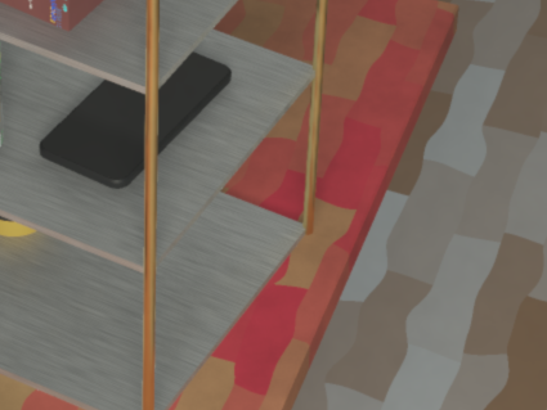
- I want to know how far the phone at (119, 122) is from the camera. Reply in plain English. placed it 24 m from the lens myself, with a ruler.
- 24 m can't be right. It looks like about 1.87 m.
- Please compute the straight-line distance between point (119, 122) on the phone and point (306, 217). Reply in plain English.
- My estimate is 0.21 m.
